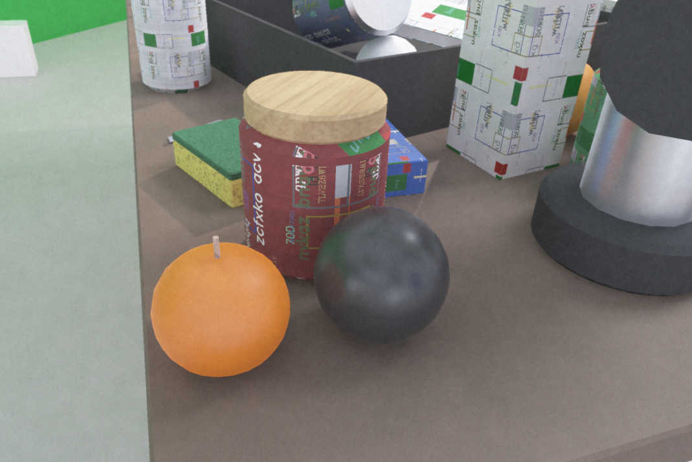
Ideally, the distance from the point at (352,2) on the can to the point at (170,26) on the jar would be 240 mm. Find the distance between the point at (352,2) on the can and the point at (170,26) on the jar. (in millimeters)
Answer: About 178 mm apart.
